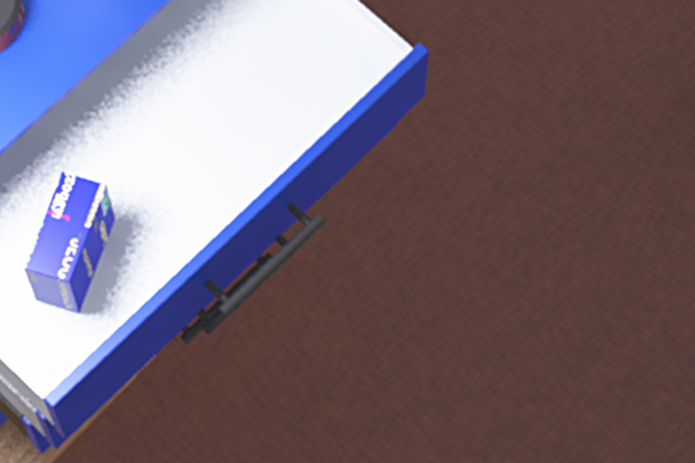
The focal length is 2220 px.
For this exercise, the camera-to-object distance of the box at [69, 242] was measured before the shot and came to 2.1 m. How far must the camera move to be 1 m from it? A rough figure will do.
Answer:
1.1 m.
